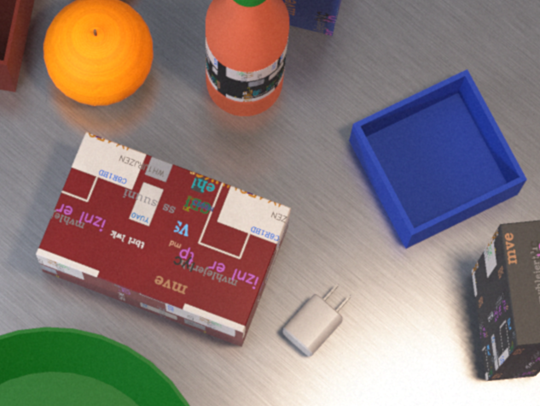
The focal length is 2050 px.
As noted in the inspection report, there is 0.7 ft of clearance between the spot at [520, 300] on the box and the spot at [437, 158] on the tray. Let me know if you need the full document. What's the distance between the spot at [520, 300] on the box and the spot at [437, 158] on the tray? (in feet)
0.7 ft.

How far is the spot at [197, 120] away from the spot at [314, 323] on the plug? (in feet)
0.6 ft.

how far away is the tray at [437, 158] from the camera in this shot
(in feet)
5.2 ft.

